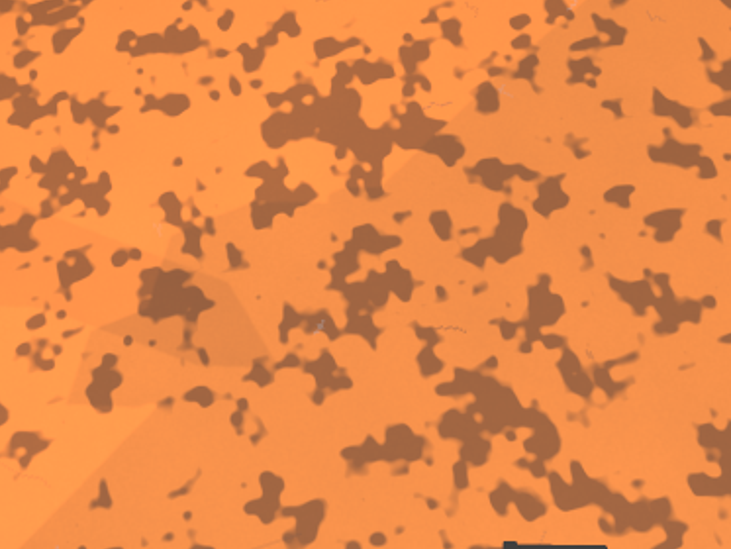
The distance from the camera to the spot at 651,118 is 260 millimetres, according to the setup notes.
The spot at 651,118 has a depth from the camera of 260 millimetres.
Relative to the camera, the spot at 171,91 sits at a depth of 259 millimetres.
